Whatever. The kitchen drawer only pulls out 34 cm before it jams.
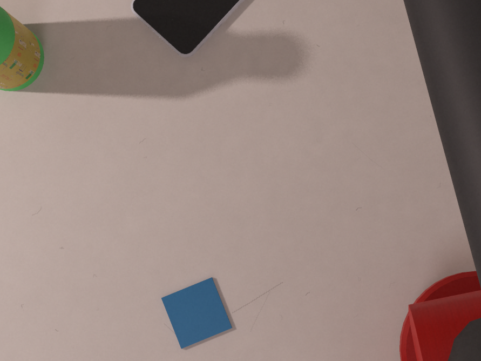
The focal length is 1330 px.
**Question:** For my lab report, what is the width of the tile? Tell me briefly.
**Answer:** Around 4.6 cm across.

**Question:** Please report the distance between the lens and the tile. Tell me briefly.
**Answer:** I'd say 111.8 cm.

